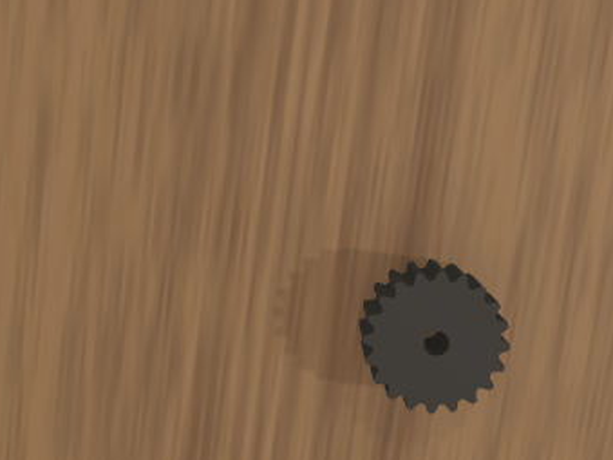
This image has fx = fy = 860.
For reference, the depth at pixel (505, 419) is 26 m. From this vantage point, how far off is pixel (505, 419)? That 26 m doesn't fit this picture. I'd estimate 26 cm.
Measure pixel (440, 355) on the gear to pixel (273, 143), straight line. 7.7 cm
